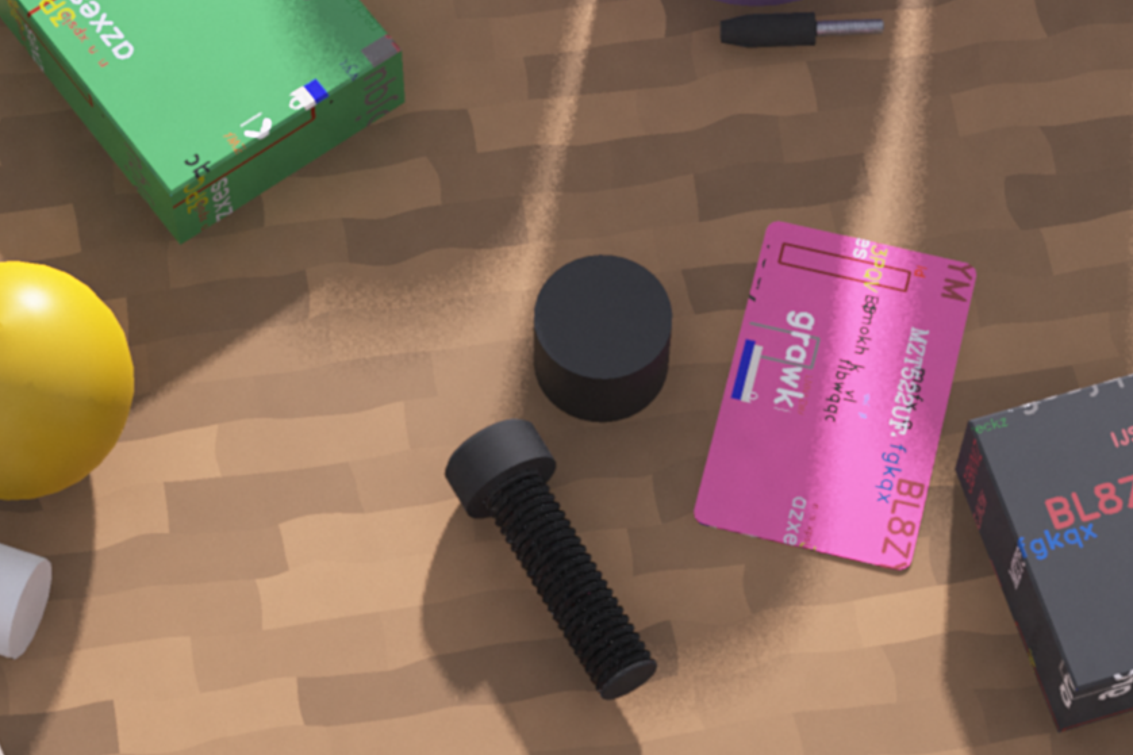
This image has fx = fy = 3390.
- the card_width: 0.054 m.
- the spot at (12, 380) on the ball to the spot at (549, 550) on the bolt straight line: 0.131 m.
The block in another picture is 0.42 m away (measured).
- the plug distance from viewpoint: 0.873 m.
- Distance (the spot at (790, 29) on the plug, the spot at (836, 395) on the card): 0.102 m.
